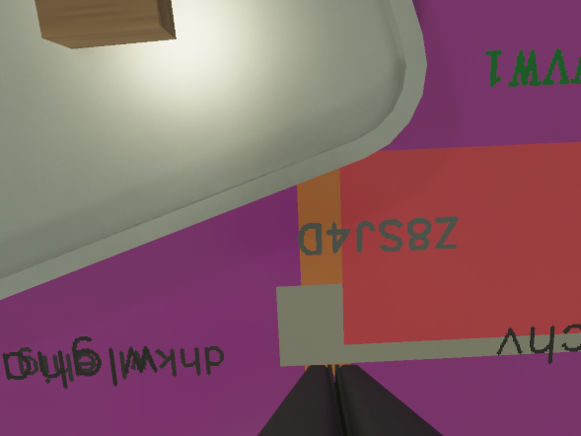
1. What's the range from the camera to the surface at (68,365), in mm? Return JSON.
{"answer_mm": 179}
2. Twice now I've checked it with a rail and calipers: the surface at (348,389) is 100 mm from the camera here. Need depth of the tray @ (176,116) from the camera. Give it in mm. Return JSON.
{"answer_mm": 158}
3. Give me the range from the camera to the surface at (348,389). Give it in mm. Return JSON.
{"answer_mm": 100}
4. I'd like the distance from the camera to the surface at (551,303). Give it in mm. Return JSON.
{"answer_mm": 177}
